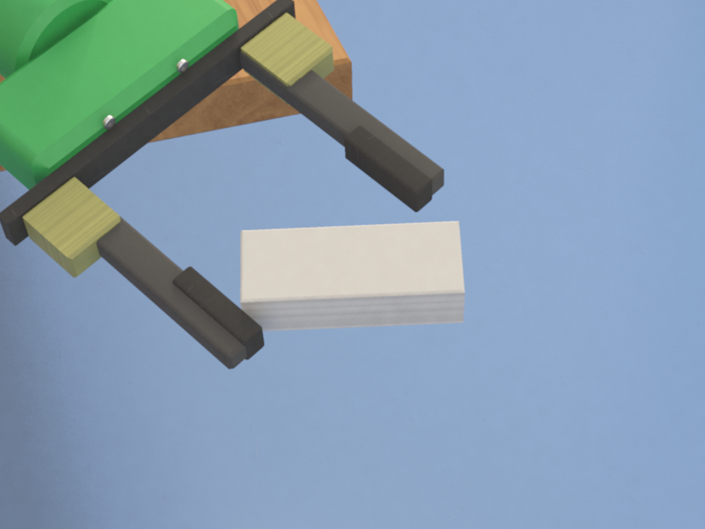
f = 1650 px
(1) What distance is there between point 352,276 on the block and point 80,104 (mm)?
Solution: 116 mm.
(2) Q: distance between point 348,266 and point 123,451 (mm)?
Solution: 1175 mm.
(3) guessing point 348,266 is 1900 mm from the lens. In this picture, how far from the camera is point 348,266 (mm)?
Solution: 531 mm.
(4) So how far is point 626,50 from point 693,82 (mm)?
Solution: 109 mm.
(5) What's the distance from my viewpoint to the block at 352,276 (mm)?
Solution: 529 mm.
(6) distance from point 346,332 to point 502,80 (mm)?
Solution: 522 mm.
